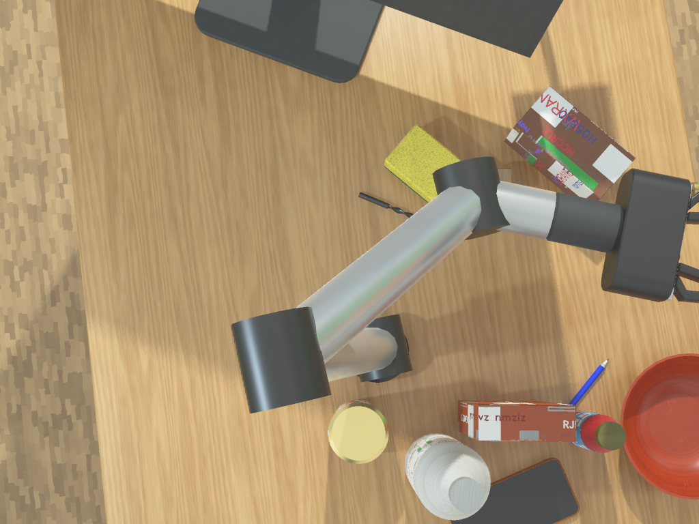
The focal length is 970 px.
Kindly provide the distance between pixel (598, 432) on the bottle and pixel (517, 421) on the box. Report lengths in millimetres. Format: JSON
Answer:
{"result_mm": 106}
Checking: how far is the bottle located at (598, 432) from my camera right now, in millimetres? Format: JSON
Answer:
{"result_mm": 1036}
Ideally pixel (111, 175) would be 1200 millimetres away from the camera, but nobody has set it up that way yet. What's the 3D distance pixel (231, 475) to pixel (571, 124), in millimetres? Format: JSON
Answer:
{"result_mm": 580}
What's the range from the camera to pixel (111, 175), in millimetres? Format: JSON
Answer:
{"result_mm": 1203}
